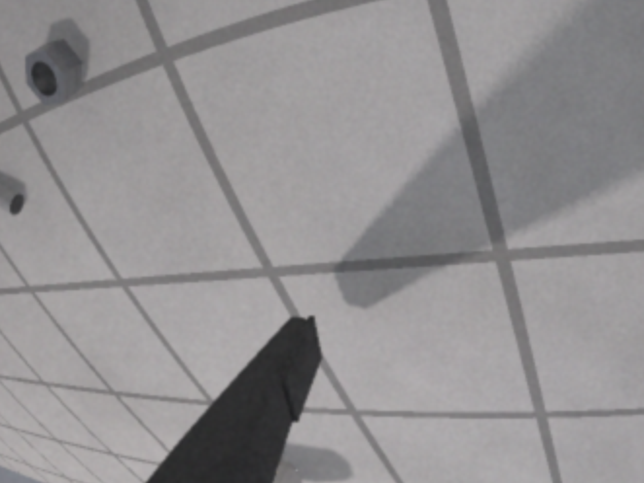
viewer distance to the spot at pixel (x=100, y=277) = 0.174 m.
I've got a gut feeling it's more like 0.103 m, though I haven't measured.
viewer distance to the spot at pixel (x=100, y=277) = 0.174 m.
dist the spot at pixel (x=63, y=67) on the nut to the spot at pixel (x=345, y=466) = 0.157 m.
